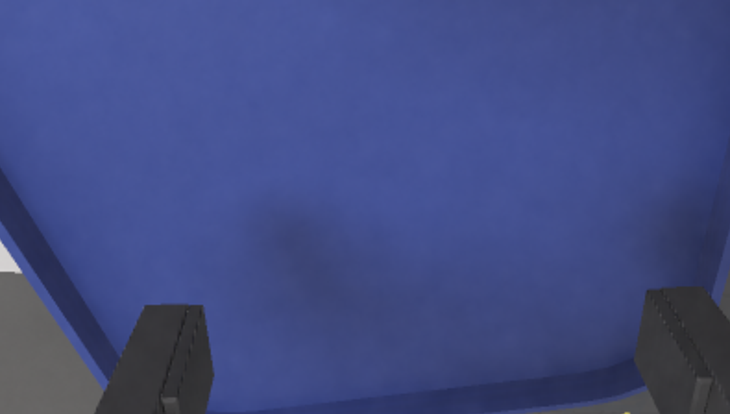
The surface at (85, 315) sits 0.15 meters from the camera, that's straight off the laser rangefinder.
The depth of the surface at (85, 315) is 0.15 meters.
